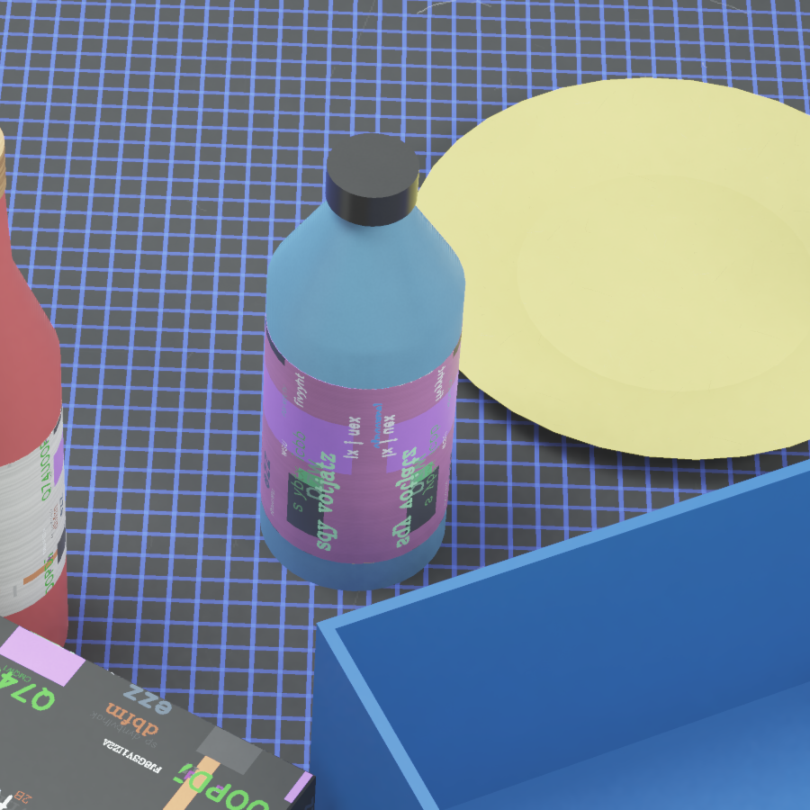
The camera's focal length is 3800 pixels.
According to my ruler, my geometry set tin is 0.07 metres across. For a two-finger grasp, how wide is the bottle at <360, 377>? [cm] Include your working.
Distance from the camera ≈ 127.3 cm
Endpoints: (264, 354), (458, 369)
Size in pixels = √((458 - 264)² + (369 - 354)²) = 195 px
True size = distance from the camera × size in pixels / focal length = 127.3 × 195 / 3800 = 6.5 cm
